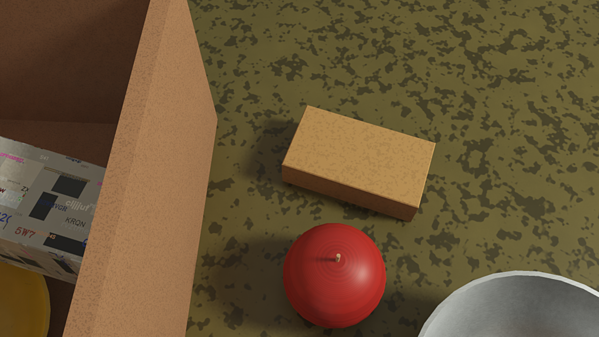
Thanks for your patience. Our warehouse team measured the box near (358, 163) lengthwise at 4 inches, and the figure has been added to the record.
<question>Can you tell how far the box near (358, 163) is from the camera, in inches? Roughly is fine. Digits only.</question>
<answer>14</answer>
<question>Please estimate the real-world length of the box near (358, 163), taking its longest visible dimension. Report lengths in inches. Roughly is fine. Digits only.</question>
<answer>4</answer>
